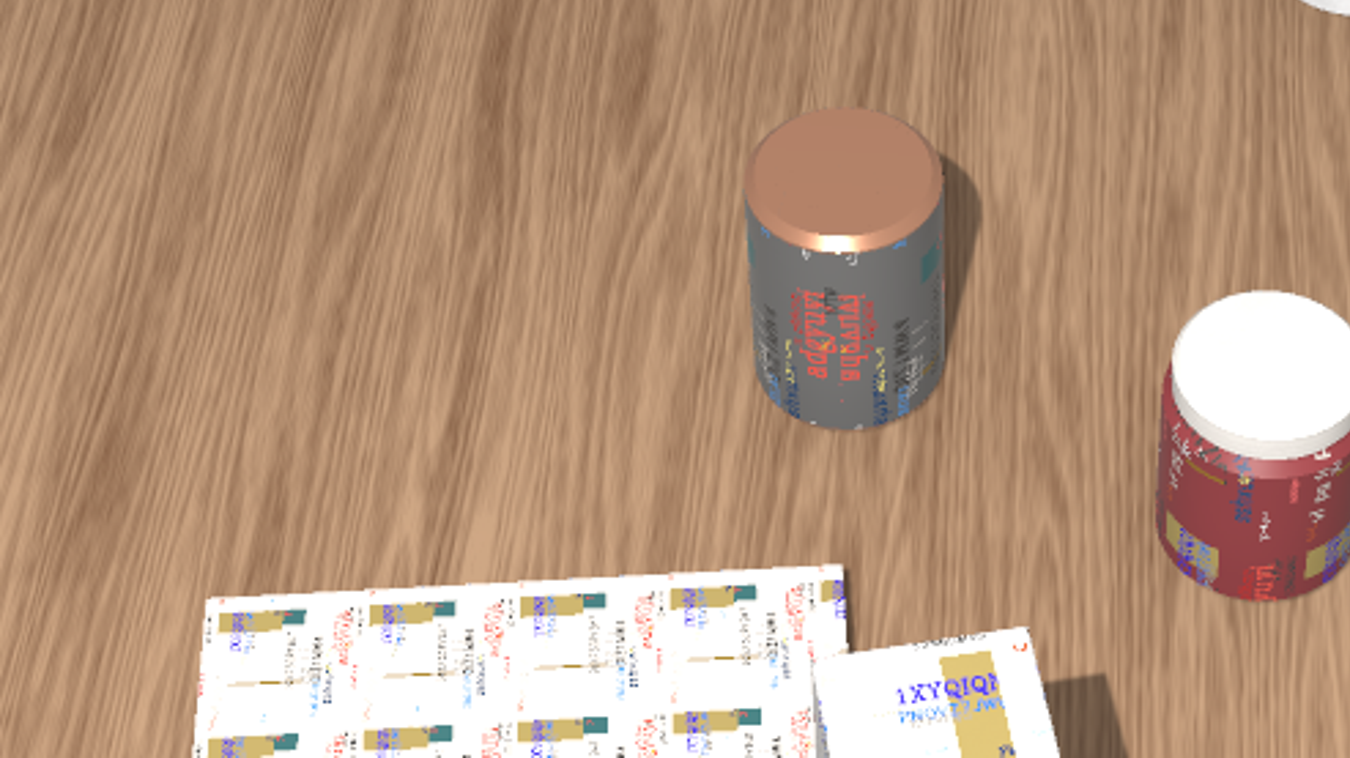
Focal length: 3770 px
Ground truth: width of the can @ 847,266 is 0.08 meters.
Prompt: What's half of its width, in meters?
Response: 0.04

